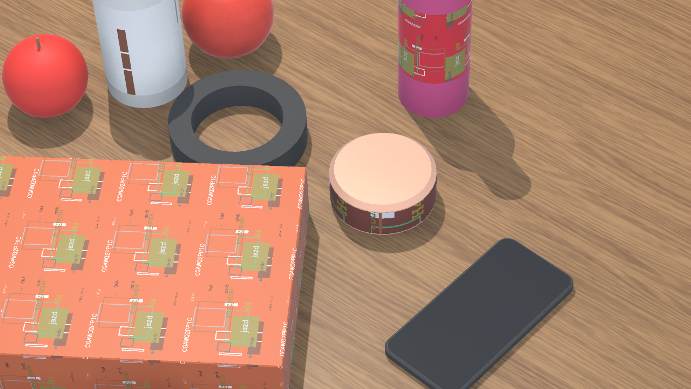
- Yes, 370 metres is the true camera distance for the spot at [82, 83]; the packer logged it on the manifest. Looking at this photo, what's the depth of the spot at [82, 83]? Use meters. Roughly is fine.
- About 1.4 metres, going by the photo. Is 370 metres a typo?
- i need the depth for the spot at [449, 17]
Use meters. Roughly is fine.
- 1.3 metres
